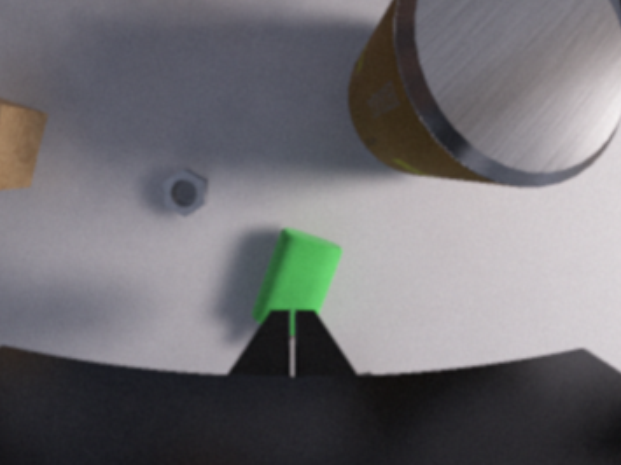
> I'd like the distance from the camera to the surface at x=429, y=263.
Roughly 0.214 meters
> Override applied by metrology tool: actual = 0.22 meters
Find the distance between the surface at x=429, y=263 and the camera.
0.22 meters
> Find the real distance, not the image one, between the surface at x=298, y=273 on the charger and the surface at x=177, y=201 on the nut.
Roughly 0.068 meters
